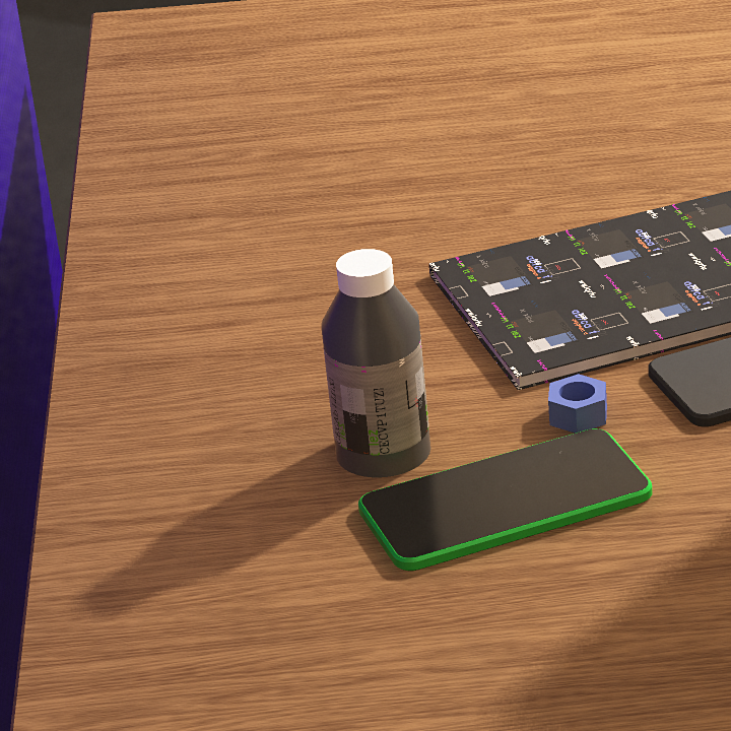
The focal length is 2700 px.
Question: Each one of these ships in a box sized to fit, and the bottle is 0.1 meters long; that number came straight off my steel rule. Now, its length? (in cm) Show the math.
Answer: True size = 10.0 cm (given)
So the length is 10.0 cm.
